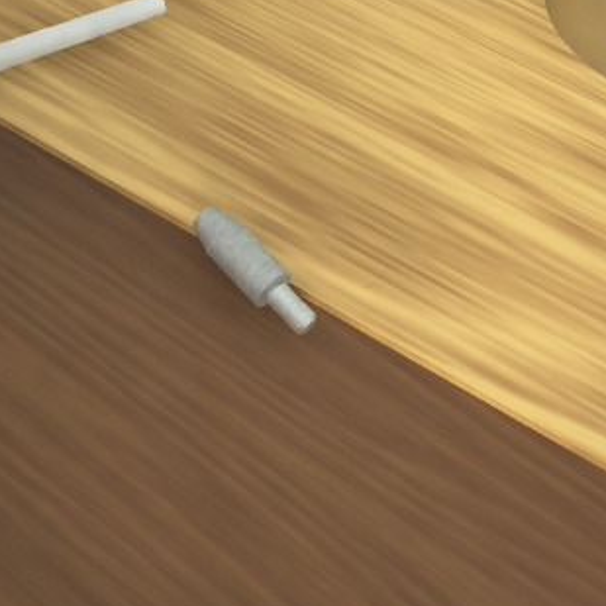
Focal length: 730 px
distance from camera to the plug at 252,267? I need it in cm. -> Around 15.2cm.
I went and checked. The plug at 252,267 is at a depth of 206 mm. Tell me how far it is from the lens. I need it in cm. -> 20.6cm.
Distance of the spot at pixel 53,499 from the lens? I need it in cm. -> Around 18.4cm.
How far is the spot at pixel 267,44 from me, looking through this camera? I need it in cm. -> Around 27.3cm.
